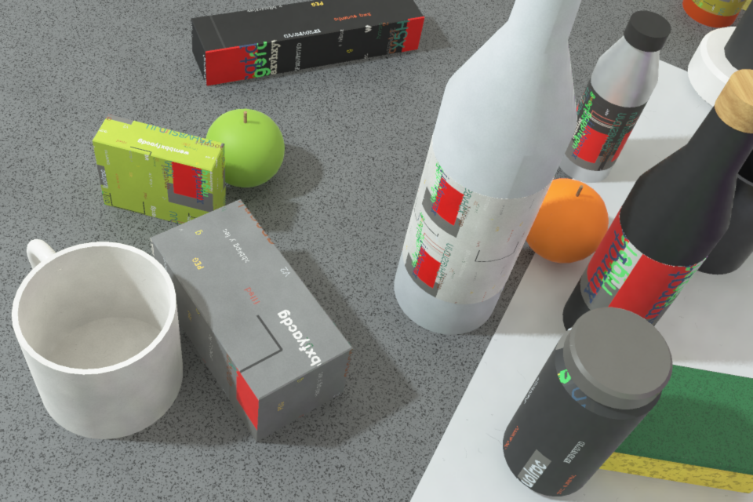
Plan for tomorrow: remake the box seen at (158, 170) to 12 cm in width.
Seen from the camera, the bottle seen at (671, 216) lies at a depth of 48.5 cm.
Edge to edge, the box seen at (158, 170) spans 9.1 cm.
